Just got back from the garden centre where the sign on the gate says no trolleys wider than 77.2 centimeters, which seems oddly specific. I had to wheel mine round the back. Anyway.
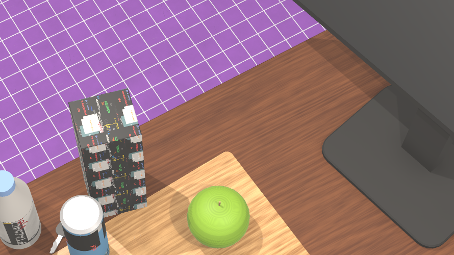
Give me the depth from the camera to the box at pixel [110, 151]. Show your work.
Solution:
Real size ≈ 7.7 cm
Edges: (80, 160), (142, 147)
Size in the image = √((142 − 80)² + (160 − 147)²) = 63 px
Focal length ≈ 980 px
Distance from the camera = focal length × real size ÷ size in the image = 980 × 7.7 ÷ 63 = 119.8 cm
